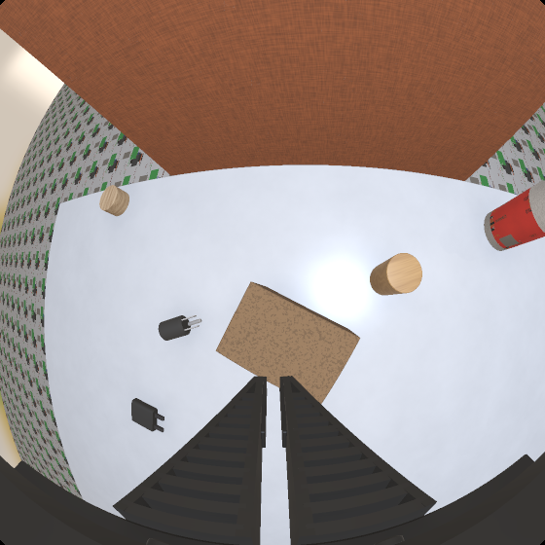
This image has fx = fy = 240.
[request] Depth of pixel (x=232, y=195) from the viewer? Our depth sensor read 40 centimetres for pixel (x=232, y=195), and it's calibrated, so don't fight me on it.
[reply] 40 centimetres
